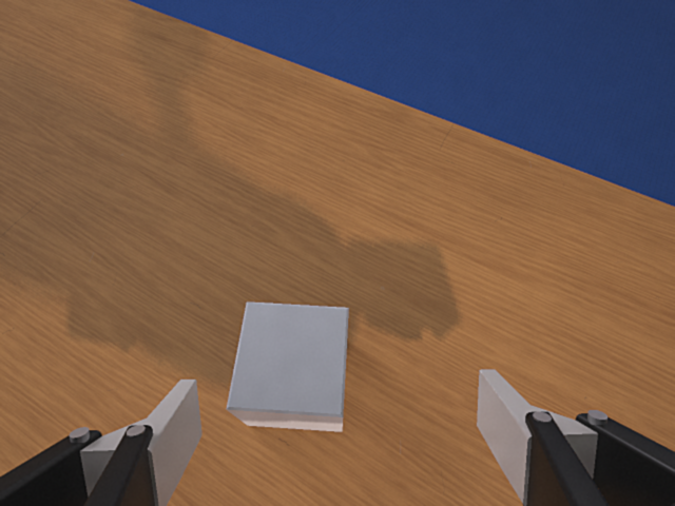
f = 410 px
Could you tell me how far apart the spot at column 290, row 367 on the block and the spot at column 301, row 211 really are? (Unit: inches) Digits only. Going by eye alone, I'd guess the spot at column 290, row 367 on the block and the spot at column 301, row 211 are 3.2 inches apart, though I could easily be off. 4.5
